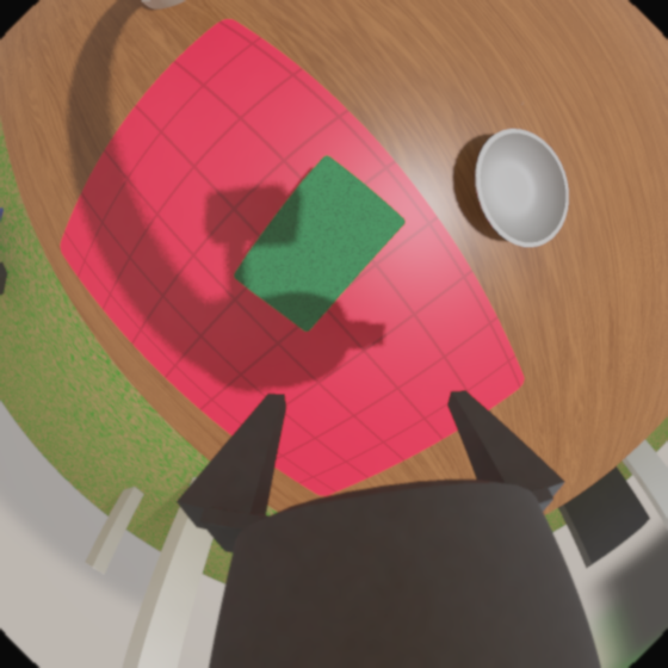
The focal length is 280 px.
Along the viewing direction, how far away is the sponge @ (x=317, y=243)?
14.6 cm
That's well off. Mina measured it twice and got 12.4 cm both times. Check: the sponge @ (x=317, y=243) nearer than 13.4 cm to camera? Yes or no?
Yes
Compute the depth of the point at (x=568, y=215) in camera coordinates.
13.7 cm
